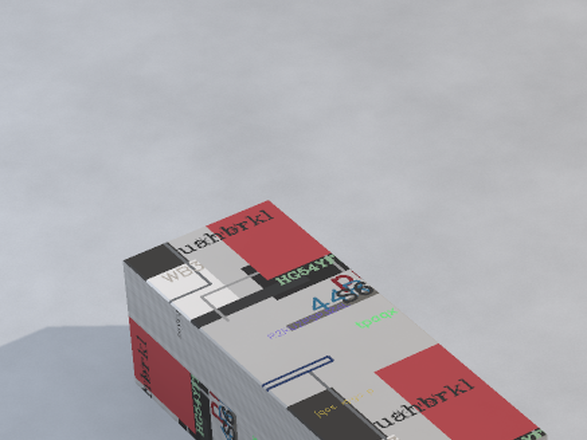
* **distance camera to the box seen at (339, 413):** 1.5 m.
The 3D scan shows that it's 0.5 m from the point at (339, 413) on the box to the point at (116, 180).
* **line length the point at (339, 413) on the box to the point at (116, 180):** 0.5 m.
